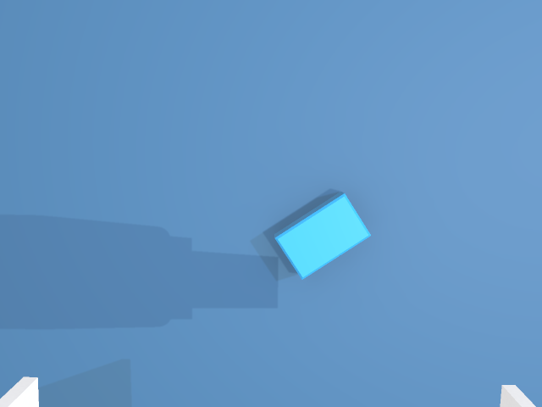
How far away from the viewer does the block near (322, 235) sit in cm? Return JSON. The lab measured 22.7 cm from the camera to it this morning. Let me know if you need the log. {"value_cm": 22.7}
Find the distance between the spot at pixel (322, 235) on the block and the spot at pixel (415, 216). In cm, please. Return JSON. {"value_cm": 4.8}
